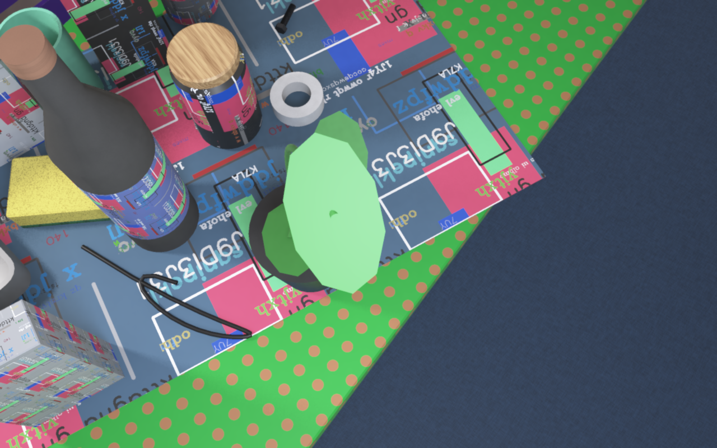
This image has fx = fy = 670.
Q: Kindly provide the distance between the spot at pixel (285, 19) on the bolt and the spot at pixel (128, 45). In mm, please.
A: It comes to 179 mm.
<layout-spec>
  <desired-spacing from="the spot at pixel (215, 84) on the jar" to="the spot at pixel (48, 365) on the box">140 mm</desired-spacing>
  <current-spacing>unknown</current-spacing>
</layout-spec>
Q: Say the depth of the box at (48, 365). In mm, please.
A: Estimated at 518 mm.
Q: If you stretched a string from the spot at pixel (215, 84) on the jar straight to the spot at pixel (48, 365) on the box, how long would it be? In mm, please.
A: Roughly 277 mm.
